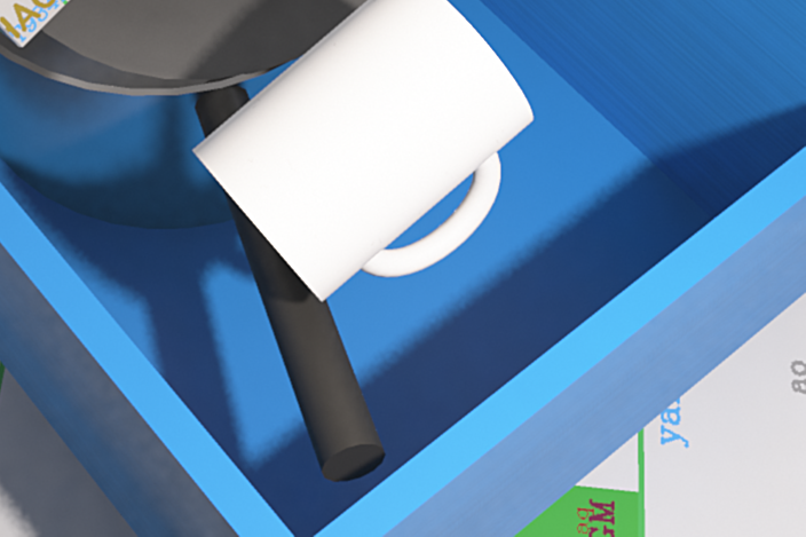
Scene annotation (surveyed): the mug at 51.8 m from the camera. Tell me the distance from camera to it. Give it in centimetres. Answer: I think there's been a mix-up: it looks like 51.8 centimeters, not 51.8 m.
